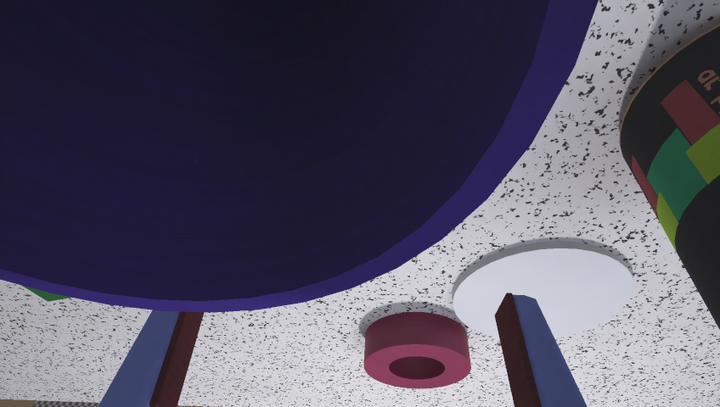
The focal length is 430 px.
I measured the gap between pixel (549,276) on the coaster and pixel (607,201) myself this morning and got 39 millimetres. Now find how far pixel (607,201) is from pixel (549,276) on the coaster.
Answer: Straight line: 39 millimetres.
